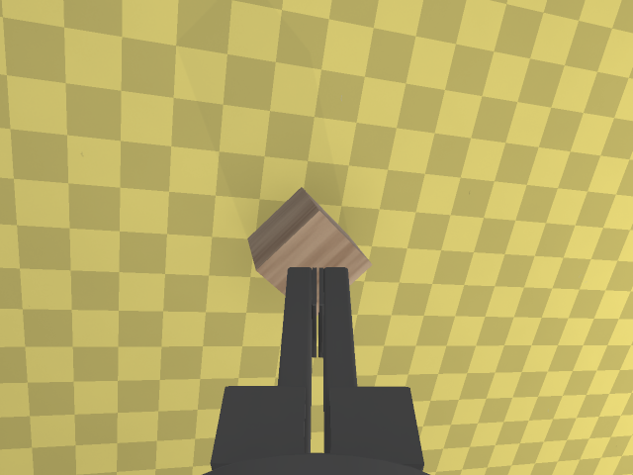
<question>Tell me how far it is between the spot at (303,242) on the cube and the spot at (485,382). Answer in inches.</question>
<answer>I get 7.9 in.</answer>
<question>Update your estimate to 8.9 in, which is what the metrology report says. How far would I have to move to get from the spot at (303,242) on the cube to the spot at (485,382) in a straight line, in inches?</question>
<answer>The answer is 8.9 in.</answer>
